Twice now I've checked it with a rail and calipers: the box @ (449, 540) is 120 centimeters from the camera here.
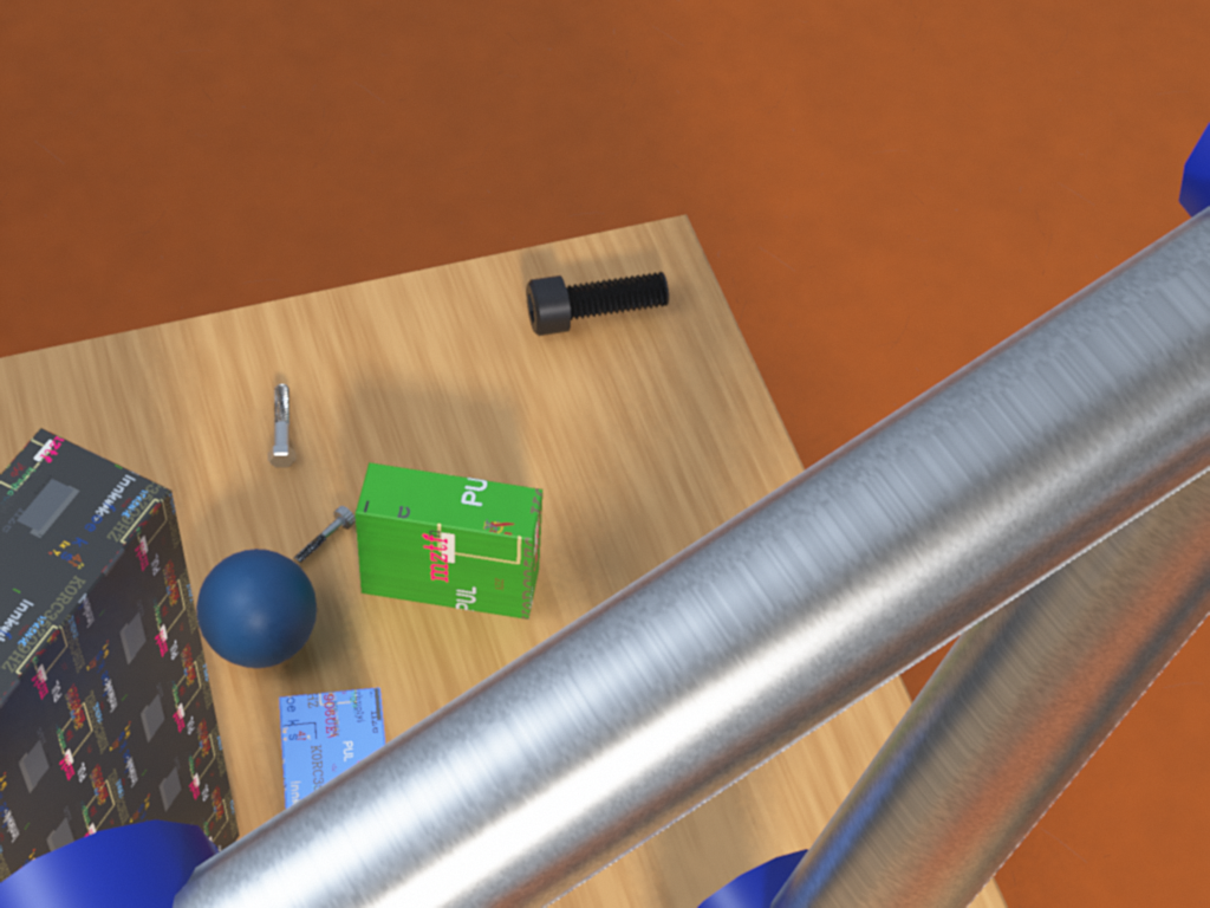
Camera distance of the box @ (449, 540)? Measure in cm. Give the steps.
Depth: about 120.0 cm, as given
There's nothing to calculate: the depth is 120.0 cm.
